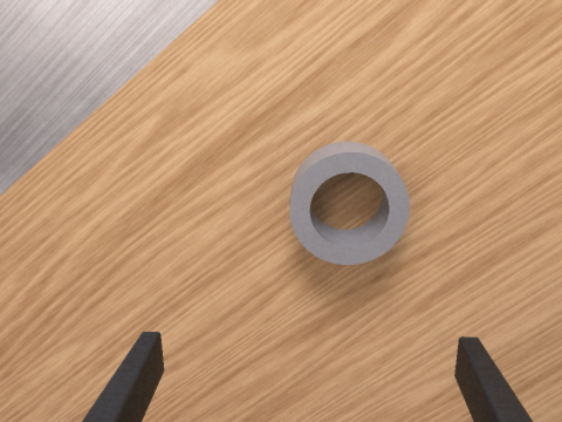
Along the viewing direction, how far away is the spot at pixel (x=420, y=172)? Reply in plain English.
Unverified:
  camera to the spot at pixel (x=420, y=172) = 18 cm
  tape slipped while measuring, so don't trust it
The camera is 22.1 cm from the spot at pixel (x=420, y=172).

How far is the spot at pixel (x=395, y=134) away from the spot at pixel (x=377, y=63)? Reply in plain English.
Straight line: 3 cm.

